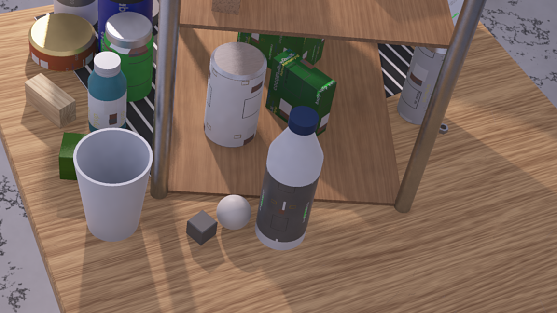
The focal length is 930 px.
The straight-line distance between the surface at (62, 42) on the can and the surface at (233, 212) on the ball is 13.5 inches.
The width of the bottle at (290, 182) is 2.2 inches.
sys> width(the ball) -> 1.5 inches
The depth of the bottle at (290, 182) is 37.2 inches.
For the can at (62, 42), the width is 3.2 inches.
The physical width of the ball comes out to 1.5 inches.
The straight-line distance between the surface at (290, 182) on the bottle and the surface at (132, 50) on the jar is 10.9 inches.
